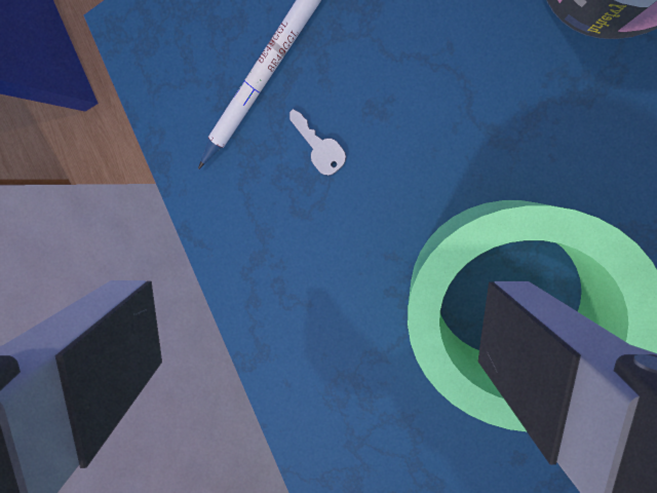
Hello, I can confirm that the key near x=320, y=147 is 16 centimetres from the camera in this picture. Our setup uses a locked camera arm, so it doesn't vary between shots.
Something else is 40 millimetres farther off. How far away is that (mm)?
200 millimetres
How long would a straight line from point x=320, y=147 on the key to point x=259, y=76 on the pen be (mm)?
39 millimetres
